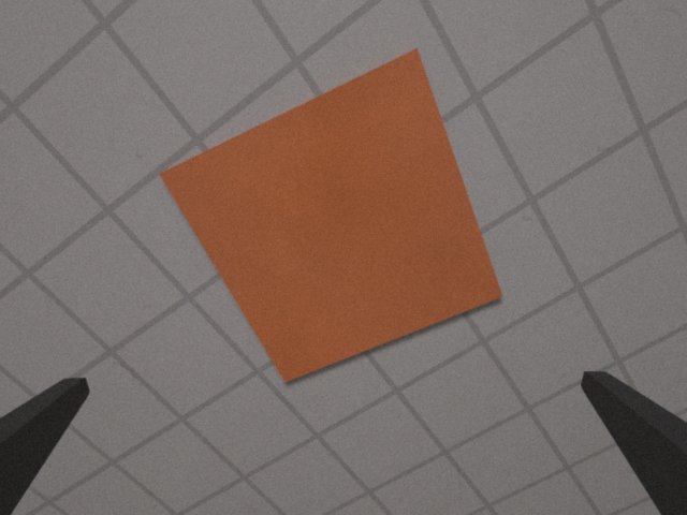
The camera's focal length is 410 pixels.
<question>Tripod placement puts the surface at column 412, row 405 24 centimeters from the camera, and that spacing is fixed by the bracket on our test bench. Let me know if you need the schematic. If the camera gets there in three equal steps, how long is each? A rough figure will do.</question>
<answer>8 centimeters</answer>
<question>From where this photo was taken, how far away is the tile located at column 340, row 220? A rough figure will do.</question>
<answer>20 centimeters</answer>
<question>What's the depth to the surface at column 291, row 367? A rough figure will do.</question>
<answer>23 centimeters</answer>
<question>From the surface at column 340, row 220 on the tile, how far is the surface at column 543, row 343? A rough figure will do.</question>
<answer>13 centimeters</answer>
